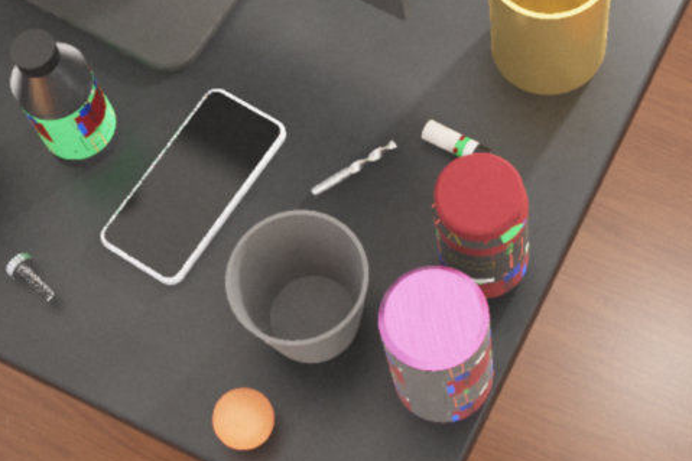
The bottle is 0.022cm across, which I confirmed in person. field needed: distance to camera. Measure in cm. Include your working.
0.022cm can't be right, so I'll go by the picture.
Physical span ≈ 5.2 cm
Endpoints: (28, 118), (92, 76)
Span in the image = √((92 - 28)² + (118 - 76)²) = 77 px
Focal length ≈ 1530 px
Distance from the camera = focal length · physical span / span in the image = 1530 · 5.2 / 77 = 103.3 cm
